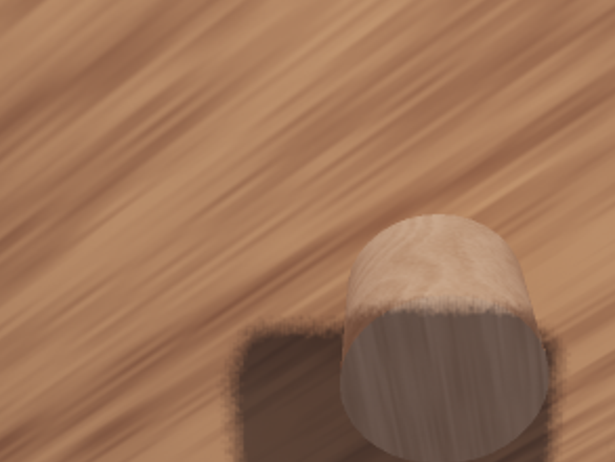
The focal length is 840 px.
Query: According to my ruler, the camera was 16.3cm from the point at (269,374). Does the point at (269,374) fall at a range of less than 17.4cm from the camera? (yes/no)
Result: Yes
